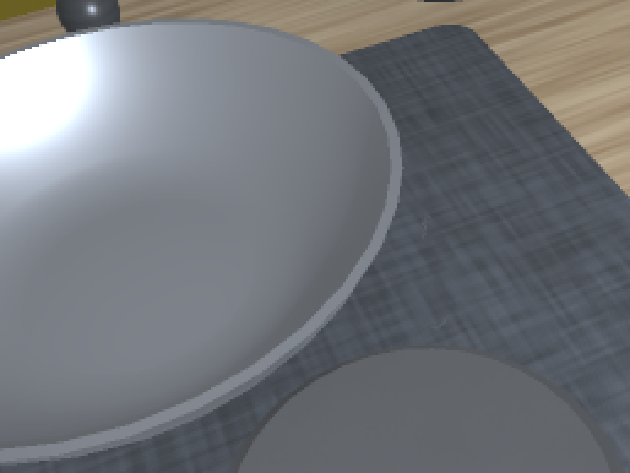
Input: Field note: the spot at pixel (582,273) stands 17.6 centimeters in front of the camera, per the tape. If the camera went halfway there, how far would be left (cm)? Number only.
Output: 8.8
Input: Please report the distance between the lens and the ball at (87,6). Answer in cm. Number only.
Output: 26.9
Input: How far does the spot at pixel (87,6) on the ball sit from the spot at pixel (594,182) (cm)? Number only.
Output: 17.1
